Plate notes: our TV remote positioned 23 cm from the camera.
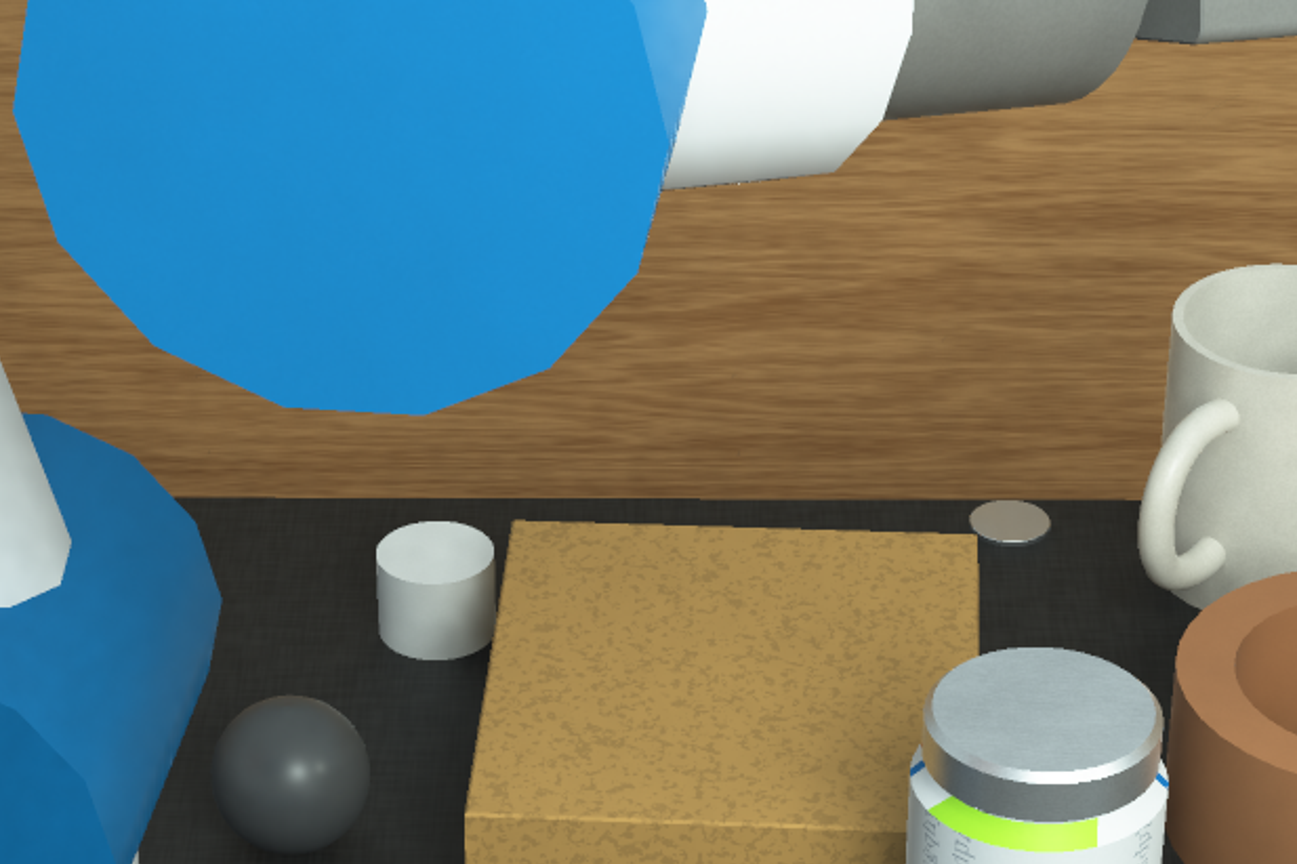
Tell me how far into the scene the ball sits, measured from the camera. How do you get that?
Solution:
Real size ≈ 4.2 cm
Opposite edges: (211, 775), (368, 775)
Size in the image = 368 − 211 = 157 px
Focal length ≈ 4120 px
Depth = focal length × real size ÷ size in the image = 4120 × 4.2 ÷ 157 = 110.2 cm
